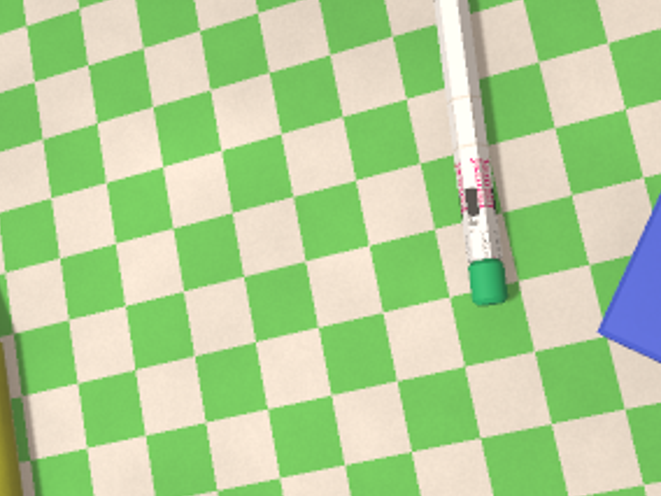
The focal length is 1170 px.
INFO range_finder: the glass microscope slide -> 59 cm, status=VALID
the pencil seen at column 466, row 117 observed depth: 25 cm.
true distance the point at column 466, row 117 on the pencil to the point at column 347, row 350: 6 cm.
